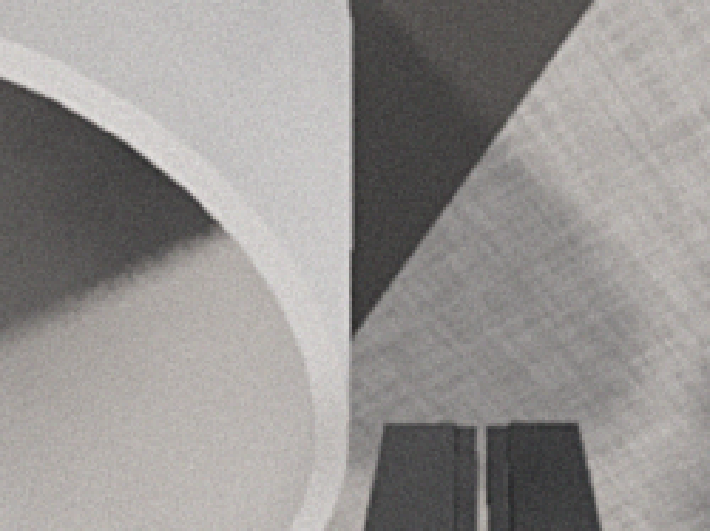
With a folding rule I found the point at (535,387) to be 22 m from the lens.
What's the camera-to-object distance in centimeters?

That 22 m doesn't fit this picture. I'd estimate 21.6 cm.

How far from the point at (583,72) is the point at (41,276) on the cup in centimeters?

9.4 cm

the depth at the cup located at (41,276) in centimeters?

15.9 cm

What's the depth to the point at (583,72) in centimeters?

17.6 cm

